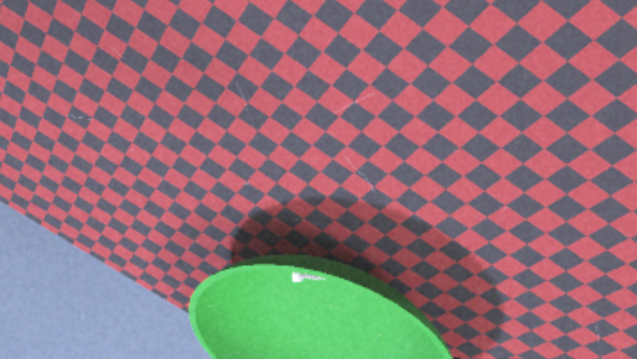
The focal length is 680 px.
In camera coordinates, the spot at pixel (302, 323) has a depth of 32.4 centimeters.
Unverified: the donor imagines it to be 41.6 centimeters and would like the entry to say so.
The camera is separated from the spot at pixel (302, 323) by 32.4 centimeters.
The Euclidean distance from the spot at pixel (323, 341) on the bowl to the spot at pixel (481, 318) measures 8 centimeters.
